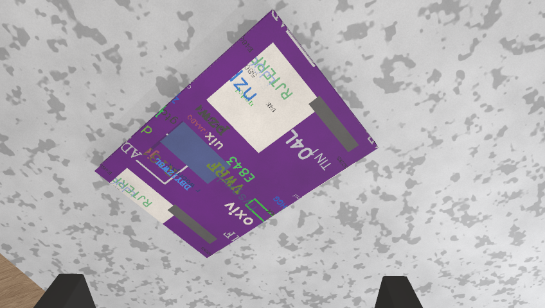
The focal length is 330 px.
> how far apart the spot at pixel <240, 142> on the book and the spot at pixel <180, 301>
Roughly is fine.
8 inches or so.
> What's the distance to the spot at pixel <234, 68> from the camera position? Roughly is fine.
Roughly 8 inches.
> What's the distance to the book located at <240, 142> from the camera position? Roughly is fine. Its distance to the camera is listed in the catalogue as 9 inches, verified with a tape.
The depth is 9 inches.
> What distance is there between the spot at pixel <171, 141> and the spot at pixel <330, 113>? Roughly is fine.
I get 4 inches.
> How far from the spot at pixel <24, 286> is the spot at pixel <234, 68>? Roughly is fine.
Straight line: 63 inches.
